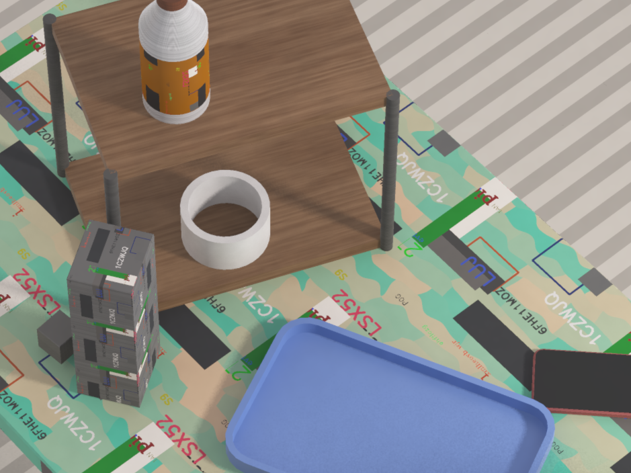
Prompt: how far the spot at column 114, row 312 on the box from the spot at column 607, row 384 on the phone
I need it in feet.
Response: approx. 1.7 feet

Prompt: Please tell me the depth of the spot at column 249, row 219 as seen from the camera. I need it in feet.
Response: approx. 11.4 feet

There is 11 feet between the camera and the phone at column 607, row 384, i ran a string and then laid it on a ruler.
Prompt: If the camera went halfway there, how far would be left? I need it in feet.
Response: 5.5 feet

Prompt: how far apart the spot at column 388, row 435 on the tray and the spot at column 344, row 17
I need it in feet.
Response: approx. 1.4 feet

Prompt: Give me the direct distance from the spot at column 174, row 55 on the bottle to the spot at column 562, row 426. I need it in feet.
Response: approx. 1.8 feet

